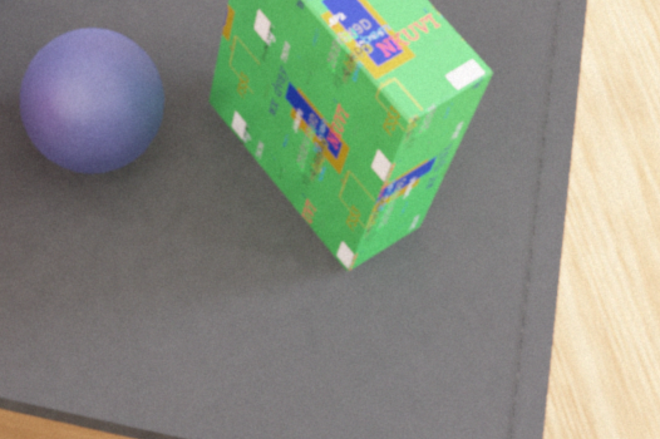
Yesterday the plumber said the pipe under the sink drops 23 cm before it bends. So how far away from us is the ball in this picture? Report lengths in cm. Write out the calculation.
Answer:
Physical size ≈ 4.1 cm
Endpoints: (20, 100), (163, 100)
Size in the image = 163 - 20 = 143 px
Focal length ≈ 1620 px
Depth = focal length × physical size / size in the image = 1620 × 4.1 / 143 = 46.4 cm
